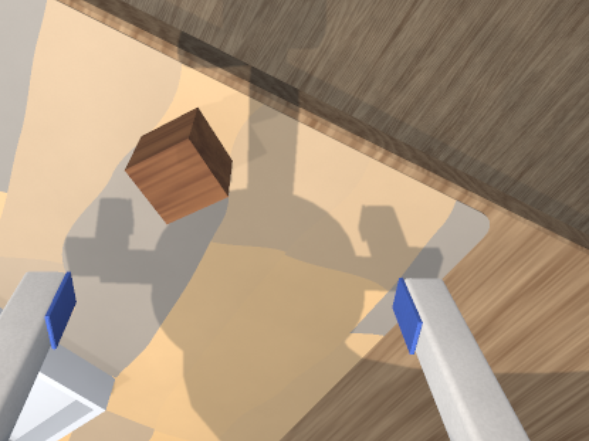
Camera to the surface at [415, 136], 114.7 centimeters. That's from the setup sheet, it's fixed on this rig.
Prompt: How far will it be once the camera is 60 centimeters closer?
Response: 54.7 centimeters

